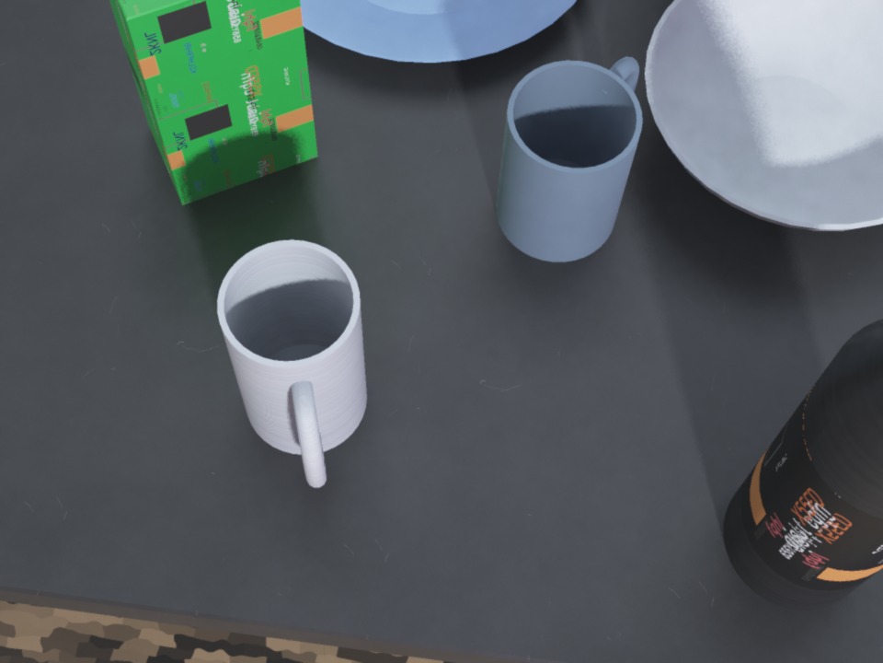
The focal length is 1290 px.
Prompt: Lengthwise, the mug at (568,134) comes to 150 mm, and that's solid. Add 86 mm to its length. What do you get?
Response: 236 mm.

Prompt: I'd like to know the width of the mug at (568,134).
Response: 89 mm.

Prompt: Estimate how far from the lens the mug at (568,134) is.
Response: 970 mm.

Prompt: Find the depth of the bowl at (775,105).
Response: 1028 mm.

